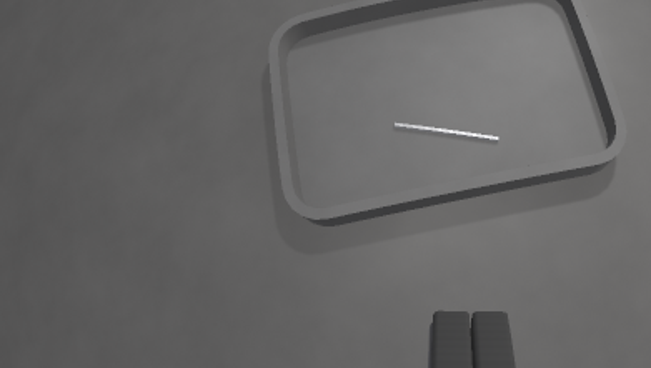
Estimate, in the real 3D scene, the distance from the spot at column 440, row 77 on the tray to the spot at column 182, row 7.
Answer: about 24.7 cm
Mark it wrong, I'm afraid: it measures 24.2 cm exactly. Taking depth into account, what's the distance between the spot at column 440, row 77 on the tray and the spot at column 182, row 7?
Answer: 24.2 cm
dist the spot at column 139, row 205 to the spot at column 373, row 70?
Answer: about 20.6 cm
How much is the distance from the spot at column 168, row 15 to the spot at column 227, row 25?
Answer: about 6.7 cm
